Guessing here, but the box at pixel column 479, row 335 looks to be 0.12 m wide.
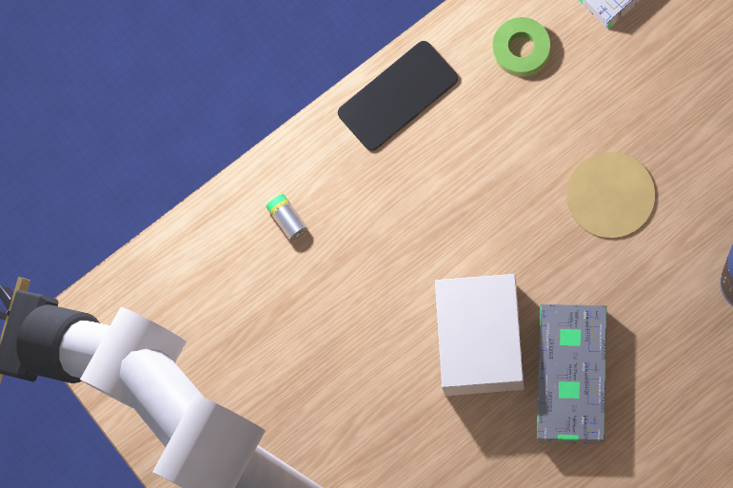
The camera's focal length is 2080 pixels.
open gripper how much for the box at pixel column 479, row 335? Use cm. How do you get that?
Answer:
Distance: about 236.4 cm
Edge pixels: (439, 337), (519, 331)
Size in pixels = sqrt((519 - 439)^2 + (337 - 331)^2) = 80 px
Actual size = distance * size in pixels / focal length = 236.4 * 80 / 2080 = 9.1 cm
